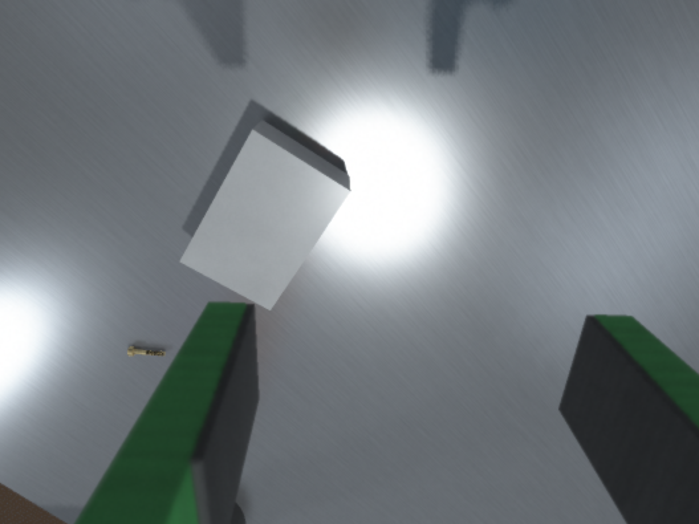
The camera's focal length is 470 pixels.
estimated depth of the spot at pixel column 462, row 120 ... 22.5 cm
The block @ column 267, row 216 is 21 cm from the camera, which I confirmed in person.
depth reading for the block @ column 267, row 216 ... 21 cm
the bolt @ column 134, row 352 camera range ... 26.7 cm
